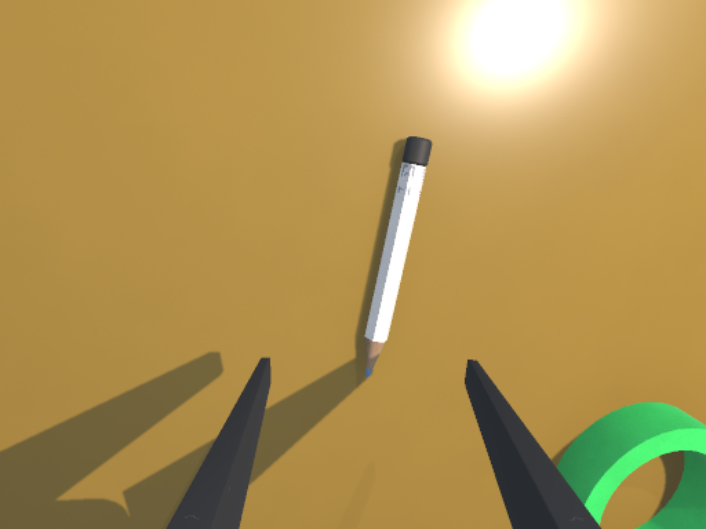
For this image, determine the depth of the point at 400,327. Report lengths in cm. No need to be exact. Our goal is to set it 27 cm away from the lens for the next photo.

I'd say 20 cm.

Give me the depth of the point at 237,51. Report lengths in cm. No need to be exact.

The depth is 16 cm.

